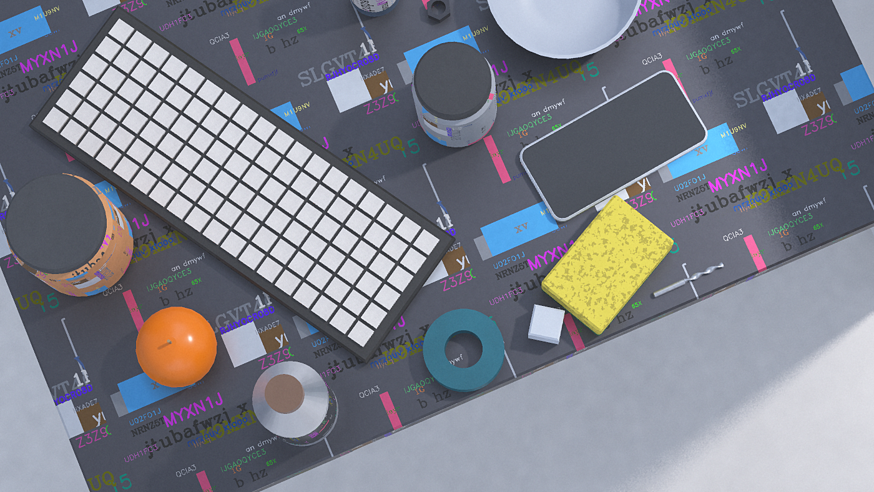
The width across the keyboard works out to 0.13 m.
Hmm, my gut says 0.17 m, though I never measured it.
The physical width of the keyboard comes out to 0.13 m.
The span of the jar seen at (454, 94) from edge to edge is 0.07 m.
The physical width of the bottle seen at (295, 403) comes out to 0.06 m.
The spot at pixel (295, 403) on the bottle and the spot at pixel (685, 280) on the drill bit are 0.36 m apart.
